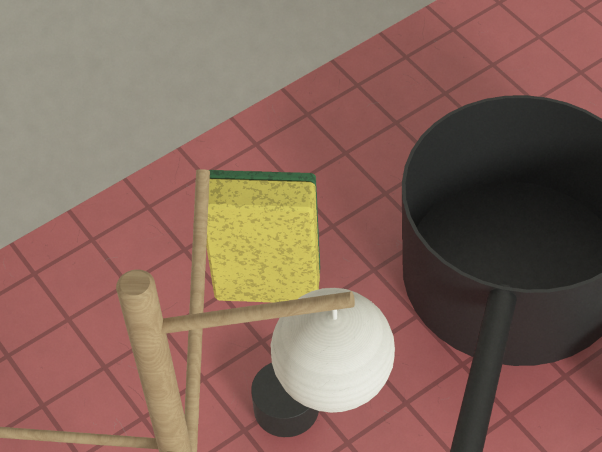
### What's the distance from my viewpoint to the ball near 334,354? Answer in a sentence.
It's about 24 inches away.

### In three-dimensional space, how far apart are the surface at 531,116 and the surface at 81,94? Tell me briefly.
Somewhere around 58 inches.

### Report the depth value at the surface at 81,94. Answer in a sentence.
The camera is 99 inches from the surface at 81,94.

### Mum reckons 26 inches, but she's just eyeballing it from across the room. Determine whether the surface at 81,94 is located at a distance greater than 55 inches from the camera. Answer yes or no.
yes

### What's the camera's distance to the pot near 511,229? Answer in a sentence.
The pot near 511,229 sits about 48 inches away.

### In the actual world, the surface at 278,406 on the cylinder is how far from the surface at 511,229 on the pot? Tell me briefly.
Approximately 11 inches.

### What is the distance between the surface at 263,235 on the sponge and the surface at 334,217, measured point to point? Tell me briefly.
About 16 inches apart.

